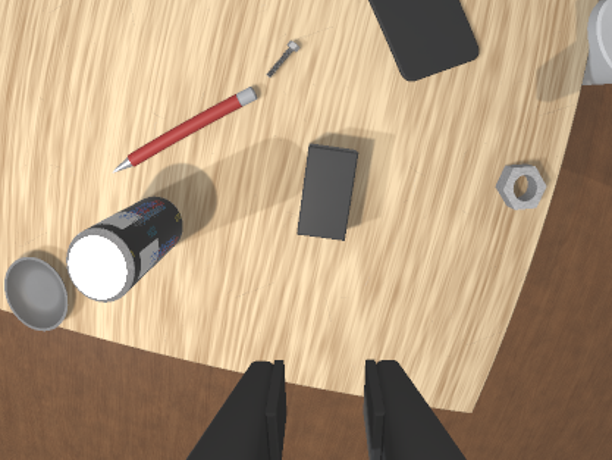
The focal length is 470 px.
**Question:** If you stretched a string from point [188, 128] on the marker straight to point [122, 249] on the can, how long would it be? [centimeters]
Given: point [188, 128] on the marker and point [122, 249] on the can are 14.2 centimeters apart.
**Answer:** I get 14.2 centimeters.

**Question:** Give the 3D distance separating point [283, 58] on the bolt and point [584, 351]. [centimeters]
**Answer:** It comes to 140.7 centimeters.

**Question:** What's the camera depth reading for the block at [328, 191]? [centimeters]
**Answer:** Depth: 38 centimeters.

